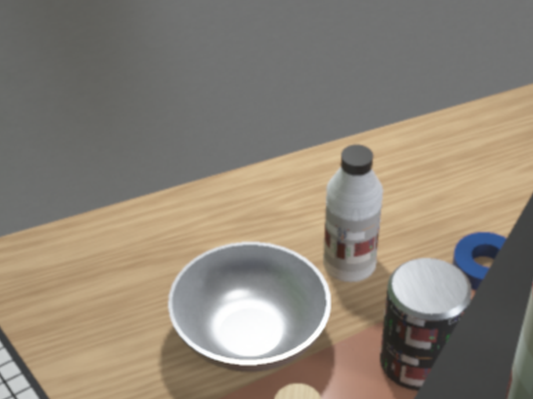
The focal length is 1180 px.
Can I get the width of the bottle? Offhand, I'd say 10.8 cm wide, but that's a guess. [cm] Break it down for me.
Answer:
Distance from the camera ≈ 113.2 cm
Opposite edges: (326, 211), (380, 214)
Span in pixels = √((380 - 326)² + (214 - 211)²) = 54 px
Actual span = distance from the camera × span in pixels / focal length = 113.2 × 54 / 1180 = 5.2 cm
